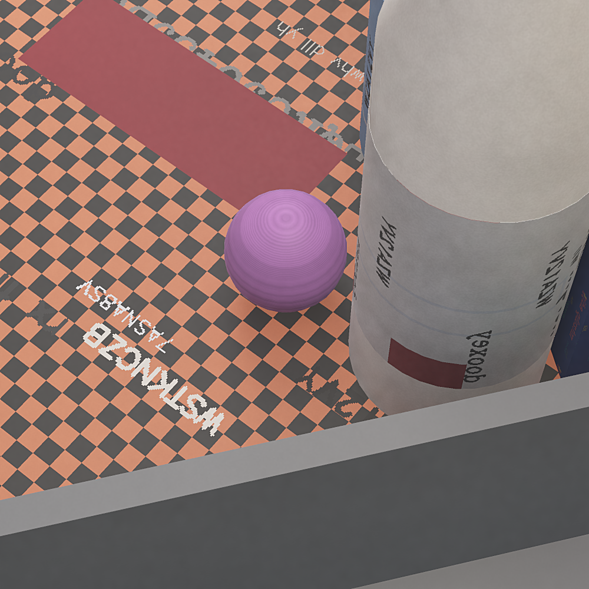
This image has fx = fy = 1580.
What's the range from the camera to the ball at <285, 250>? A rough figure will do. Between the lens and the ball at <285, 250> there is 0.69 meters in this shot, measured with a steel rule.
0.69 meters
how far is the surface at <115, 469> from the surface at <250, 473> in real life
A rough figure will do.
0.17 meters
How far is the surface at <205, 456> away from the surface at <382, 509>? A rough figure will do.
0.08 meters
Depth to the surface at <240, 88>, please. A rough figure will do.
0.8 meters
